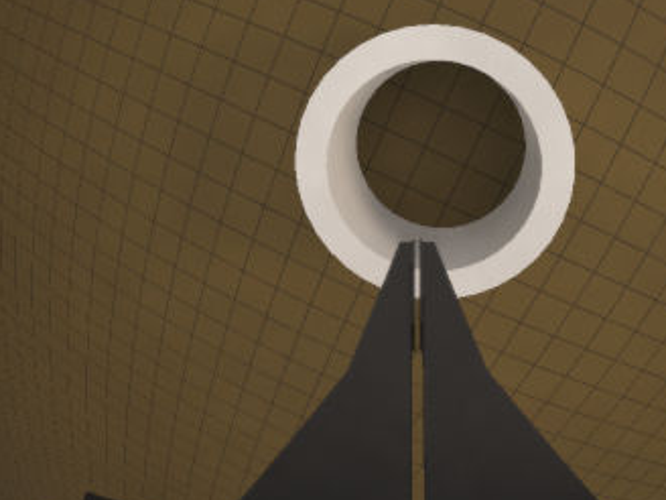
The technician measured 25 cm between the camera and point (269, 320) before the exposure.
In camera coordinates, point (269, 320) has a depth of 25 cm.
